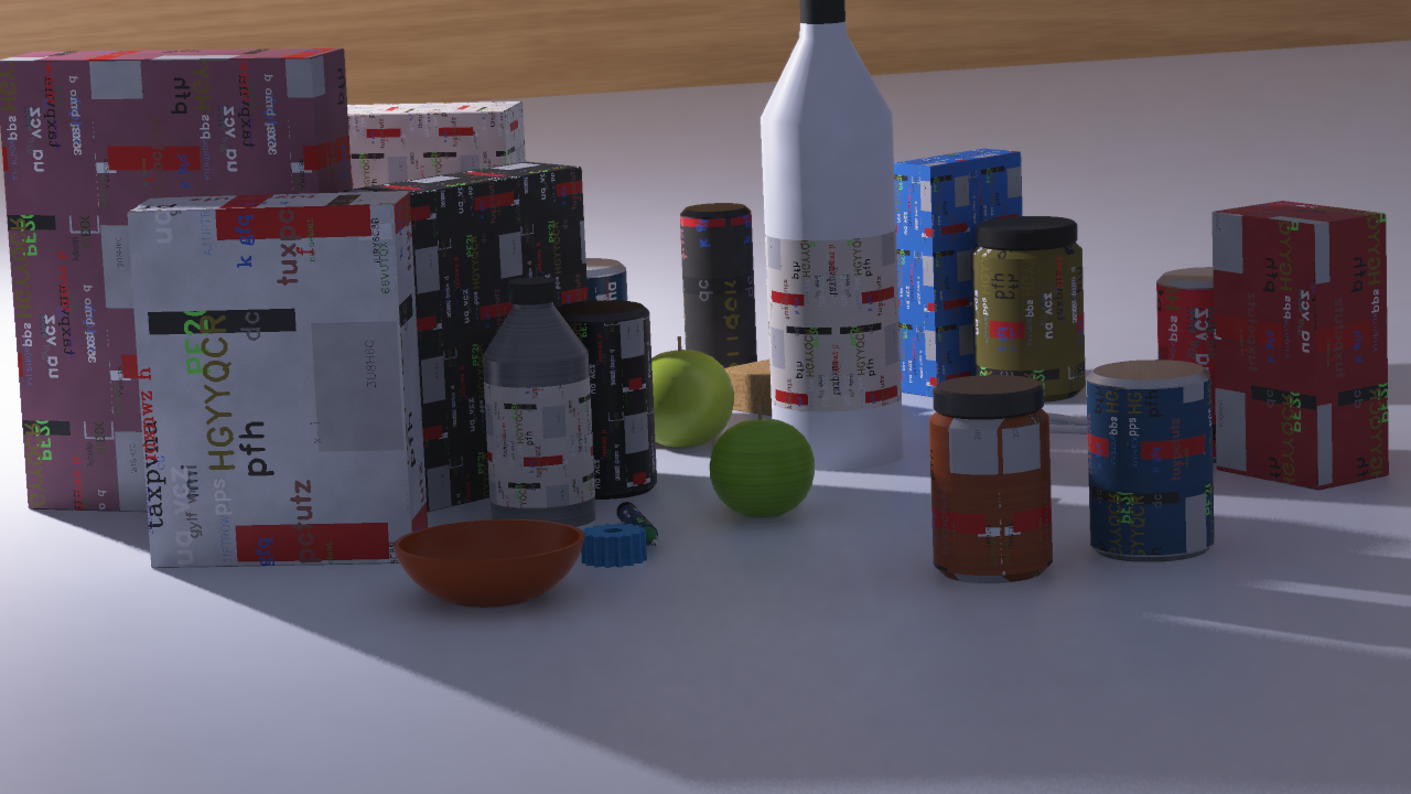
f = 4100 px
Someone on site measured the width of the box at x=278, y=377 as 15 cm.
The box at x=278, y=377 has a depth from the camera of 219 cm.
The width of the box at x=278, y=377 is 15 cm.
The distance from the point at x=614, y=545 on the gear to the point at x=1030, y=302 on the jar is 48 cm.
